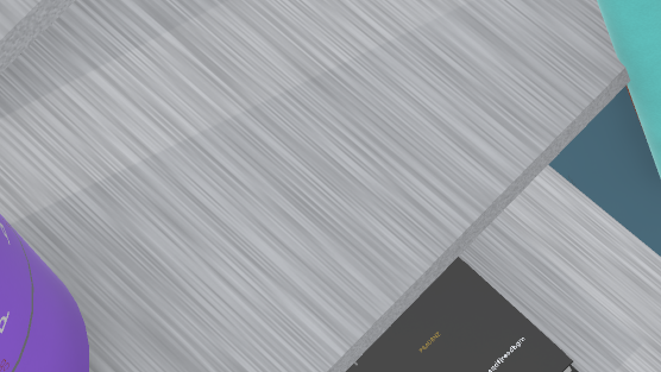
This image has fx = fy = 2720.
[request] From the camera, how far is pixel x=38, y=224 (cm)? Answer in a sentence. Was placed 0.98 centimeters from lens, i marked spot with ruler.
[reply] It looks closer to 79.9 centimeters, so I'd double-check that 0.98 centimeters.
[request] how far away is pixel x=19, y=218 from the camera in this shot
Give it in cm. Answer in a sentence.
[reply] The depth is 80.2 centimeters.
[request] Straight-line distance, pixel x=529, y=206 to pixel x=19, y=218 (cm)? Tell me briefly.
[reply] Close to 26.8 centimeters.
